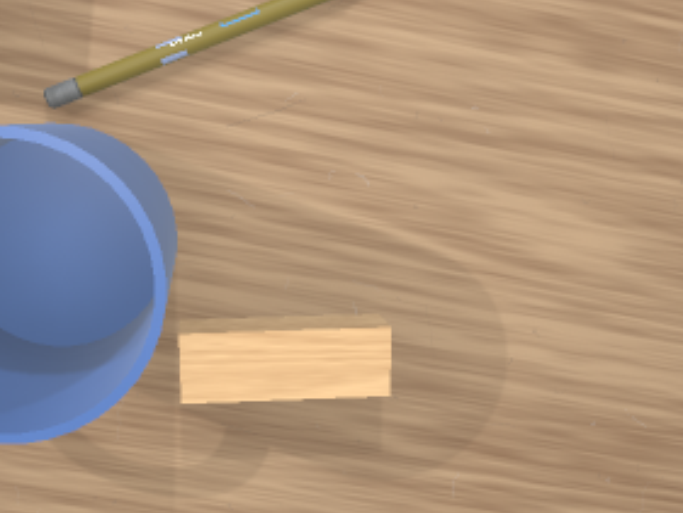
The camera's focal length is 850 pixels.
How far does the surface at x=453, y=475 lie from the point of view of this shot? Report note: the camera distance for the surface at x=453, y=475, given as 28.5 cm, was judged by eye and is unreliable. 34.1 cm
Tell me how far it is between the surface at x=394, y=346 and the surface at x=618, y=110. 12.1 cm
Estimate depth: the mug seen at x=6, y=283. 29.7 cm
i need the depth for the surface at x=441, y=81 31.5 cm
